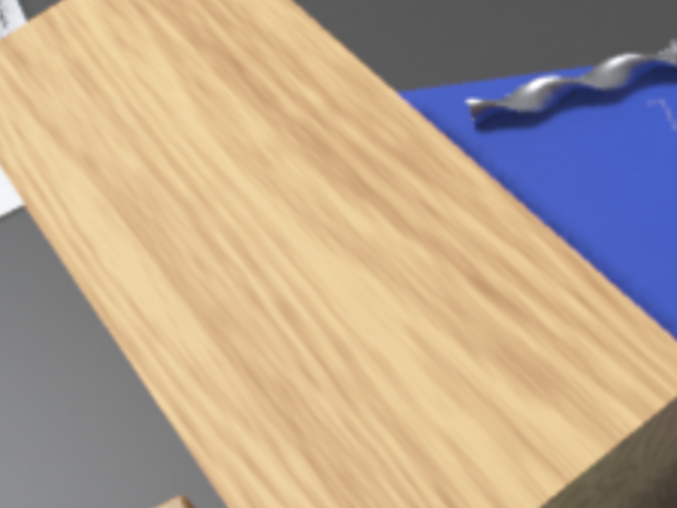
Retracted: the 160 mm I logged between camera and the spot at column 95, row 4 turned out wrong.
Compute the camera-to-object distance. approximately 216 mm
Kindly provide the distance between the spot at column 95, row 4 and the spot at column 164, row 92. approximately 33 mm
